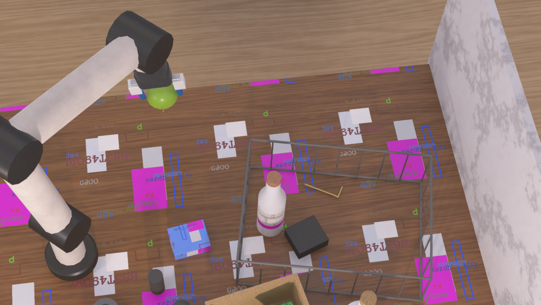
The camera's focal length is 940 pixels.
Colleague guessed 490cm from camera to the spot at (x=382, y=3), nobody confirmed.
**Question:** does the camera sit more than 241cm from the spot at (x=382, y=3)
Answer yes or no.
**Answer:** yes

